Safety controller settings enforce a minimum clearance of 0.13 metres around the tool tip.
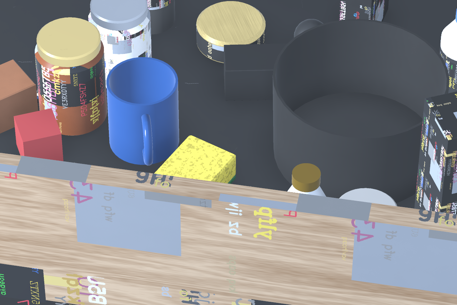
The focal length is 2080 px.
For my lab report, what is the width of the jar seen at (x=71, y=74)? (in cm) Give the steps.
Distance from the camera ≈ 241.0 cm
Edges: (36, 78), (104, 74)
Apparent size = √((104 − 36)² + (78 − 74)²) = 68 px
Physical size = distance from the camera × apparent size / focal length = 241.0 × 68 / 2080 = 7.9 cm
